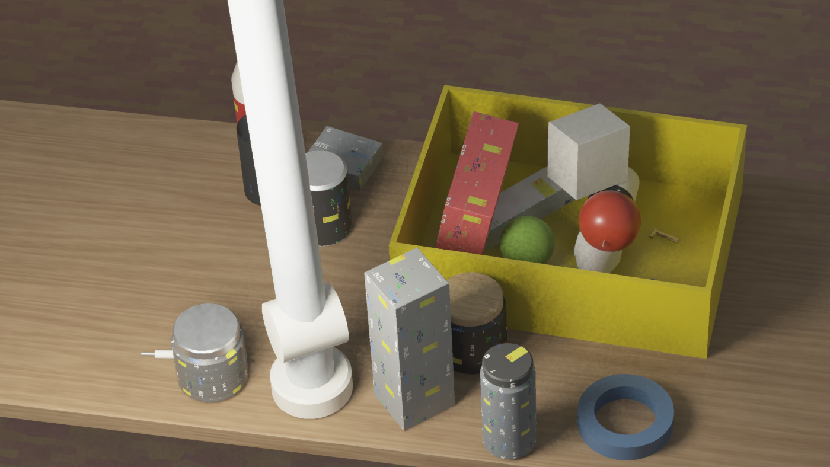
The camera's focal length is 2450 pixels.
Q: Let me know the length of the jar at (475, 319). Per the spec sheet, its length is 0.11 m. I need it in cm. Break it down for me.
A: Physical size = 11.0 cm, as given
There's nothing to calculate: the length is 11.0 cm.
